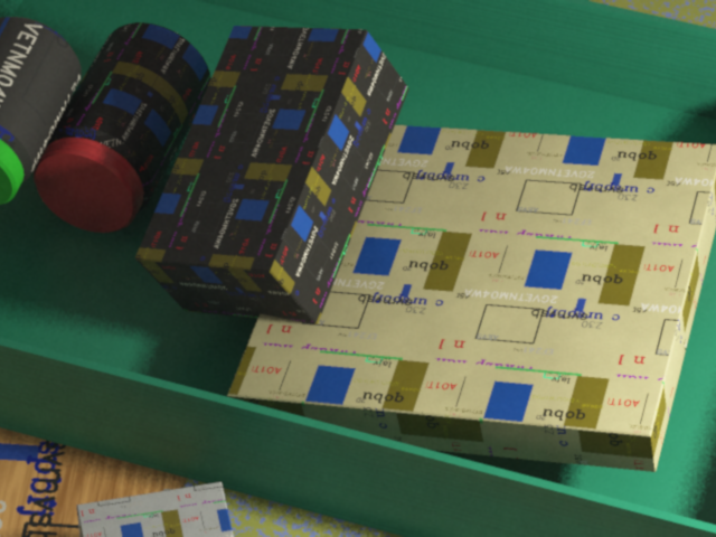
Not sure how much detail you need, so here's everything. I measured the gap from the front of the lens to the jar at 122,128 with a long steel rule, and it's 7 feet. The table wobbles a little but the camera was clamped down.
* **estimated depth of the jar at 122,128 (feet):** 7
